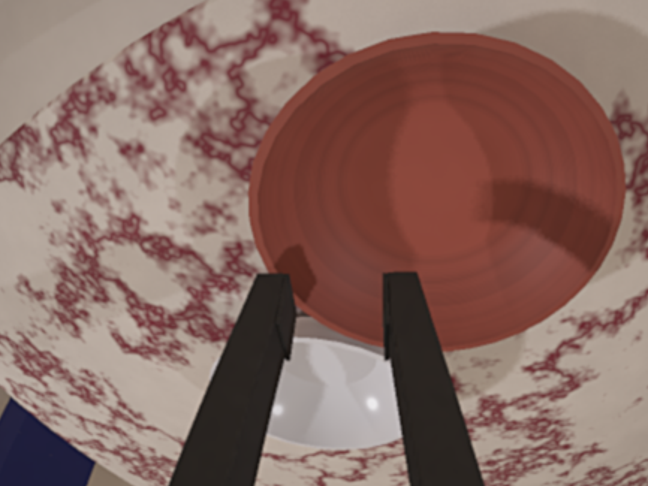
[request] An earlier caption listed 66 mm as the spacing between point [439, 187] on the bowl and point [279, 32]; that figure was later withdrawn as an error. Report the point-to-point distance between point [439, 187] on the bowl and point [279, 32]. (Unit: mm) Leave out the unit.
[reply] 76
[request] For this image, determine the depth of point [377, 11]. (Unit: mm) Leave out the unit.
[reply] 114
